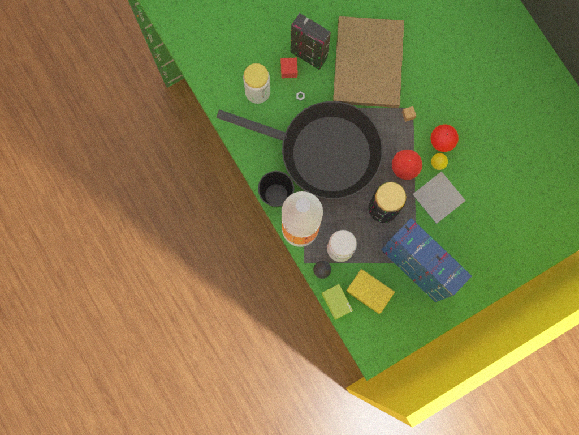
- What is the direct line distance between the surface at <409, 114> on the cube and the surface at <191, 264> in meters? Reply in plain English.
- ~1.18 m
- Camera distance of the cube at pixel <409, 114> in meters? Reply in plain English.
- About 2.04 m.
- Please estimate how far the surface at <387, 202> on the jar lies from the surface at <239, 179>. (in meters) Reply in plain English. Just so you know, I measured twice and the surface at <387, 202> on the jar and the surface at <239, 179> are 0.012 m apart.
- About 1.2 m, going by the photo. Is 0.012 m a typo?
